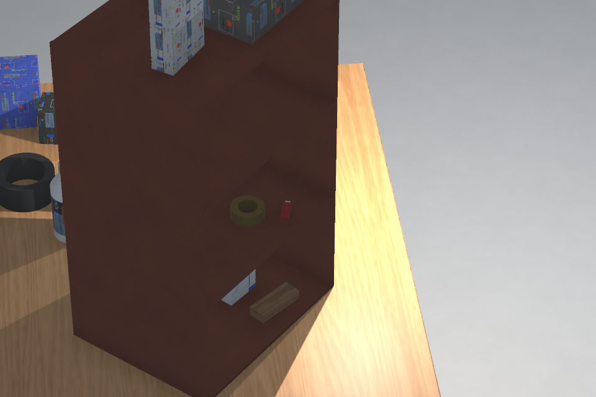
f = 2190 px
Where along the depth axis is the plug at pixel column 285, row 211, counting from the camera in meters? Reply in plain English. Depth: 3.47 m.
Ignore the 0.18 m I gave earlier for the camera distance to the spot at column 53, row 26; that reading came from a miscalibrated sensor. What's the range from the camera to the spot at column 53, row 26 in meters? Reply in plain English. The depth is 5.33 m.
